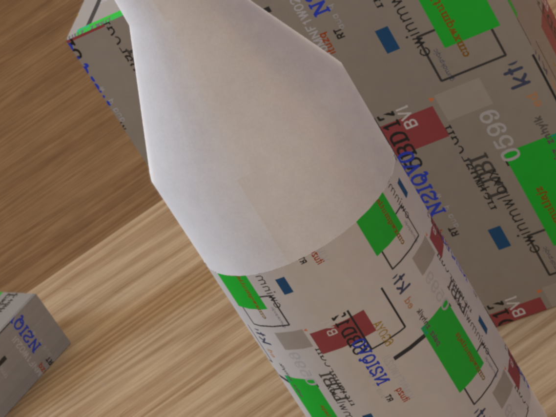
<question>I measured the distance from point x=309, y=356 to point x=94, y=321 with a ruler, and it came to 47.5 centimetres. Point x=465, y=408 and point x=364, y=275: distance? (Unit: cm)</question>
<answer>8.4 cm</answer>
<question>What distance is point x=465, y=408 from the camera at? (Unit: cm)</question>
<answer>84 cm</answer>
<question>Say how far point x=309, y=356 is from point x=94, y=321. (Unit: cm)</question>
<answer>47.5 cm</answer>
